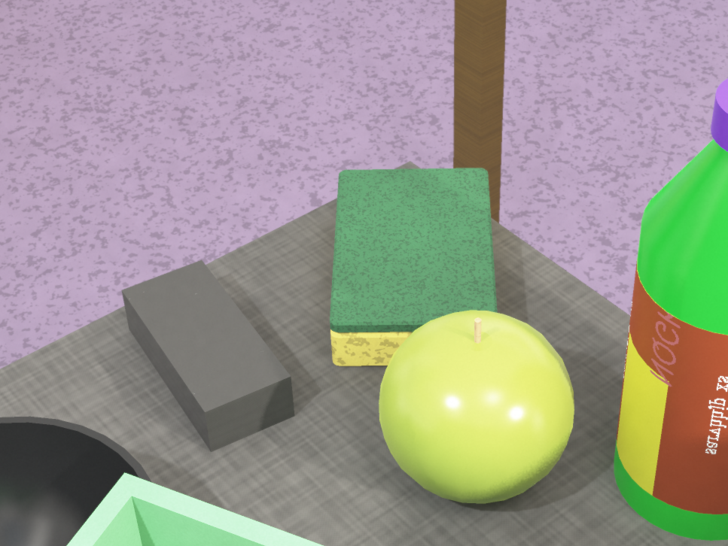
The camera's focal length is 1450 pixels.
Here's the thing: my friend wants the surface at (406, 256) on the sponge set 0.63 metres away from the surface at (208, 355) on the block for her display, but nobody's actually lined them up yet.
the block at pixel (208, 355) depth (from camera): 0.587 metres.
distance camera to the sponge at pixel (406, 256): 0.624 metres.
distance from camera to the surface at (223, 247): 1.916 metres.
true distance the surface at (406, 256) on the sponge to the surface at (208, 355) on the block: 0.098 metres.
